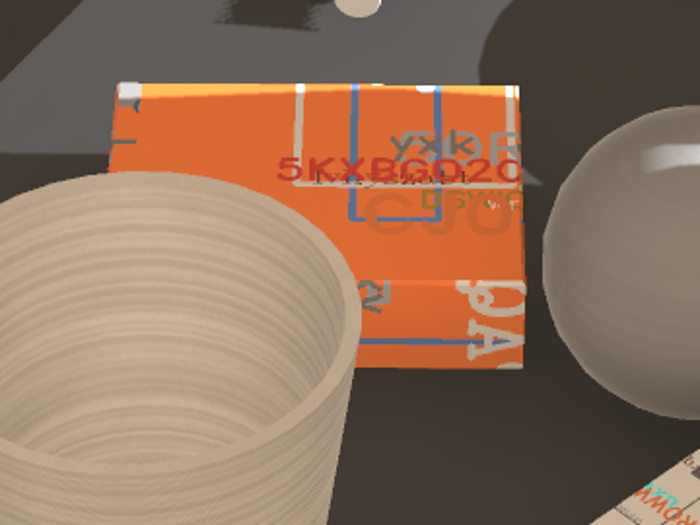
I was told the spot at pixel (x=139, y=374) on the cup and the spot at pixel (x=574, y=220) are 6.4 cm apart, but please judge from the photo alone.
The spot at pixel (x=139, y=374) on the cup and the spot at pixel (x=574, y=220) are 10 cm apart.
